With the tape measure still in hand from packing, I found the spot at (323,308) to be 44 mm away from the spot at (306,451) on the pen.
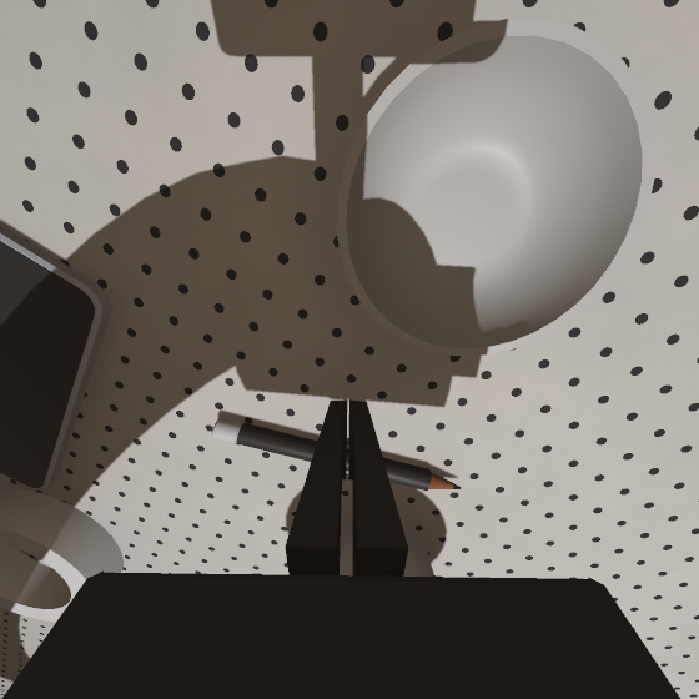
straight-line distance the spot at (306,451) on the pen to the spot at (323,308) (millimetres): 44
